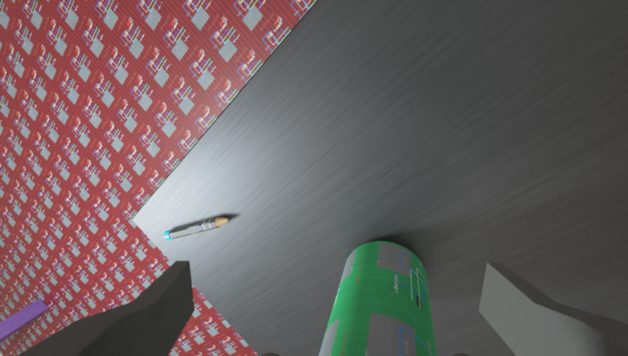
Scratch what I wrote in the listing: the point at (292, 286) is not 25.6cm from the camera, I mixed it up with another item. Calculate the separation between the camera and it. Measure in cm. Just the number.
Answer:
27.1
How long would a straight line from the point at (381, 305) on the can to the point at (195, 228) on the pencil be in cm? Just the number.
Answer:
19
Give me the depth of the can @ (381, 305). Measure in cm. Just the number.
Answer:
15.8
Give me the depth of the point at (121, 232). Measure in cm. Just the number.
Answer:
170.2
